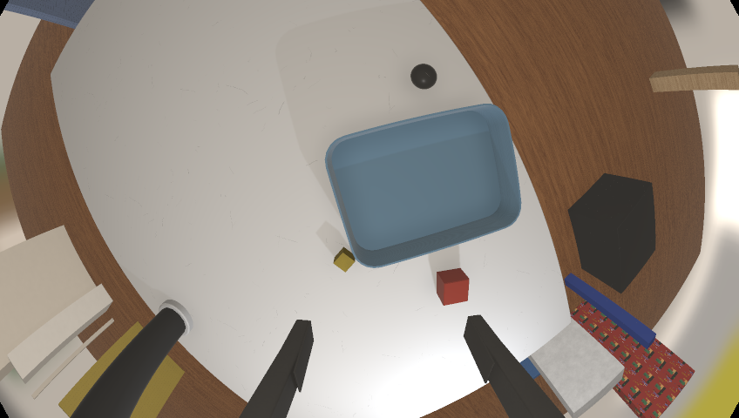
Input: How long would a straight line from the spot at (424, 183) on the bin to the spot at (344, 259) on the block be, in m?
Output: 0.174 metres
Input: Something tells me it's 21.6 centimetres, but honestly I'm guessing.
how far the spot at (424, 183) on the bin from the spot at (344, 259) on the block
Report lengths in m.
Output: 0.174 metres
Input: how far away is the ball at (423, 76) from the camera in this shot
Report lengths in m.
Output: 0.328 metres
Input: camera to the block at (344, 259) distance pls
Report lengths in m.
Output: 0.398 metres
